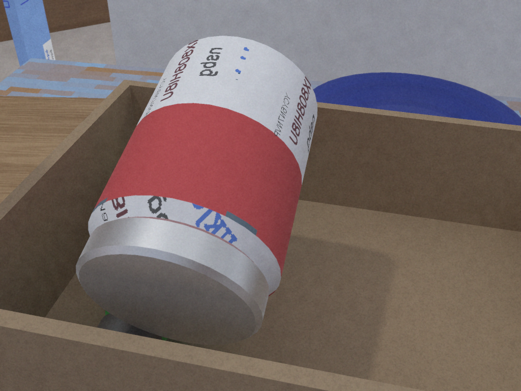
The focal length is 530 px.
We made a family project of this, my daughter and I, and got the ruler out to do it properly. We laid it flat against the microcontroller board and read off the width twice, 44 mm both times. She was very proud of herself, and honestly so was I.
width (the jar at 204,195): 71 mm
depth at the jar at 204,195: 176 mm
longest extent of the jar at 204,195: 128 mm
